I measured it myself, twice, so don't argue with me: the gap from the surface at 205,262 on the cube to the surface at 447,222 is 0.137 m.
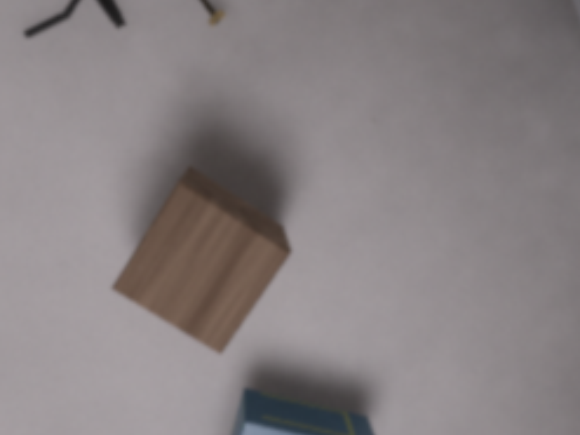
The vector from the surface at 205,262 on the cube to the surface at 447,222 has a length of 0.137 m.
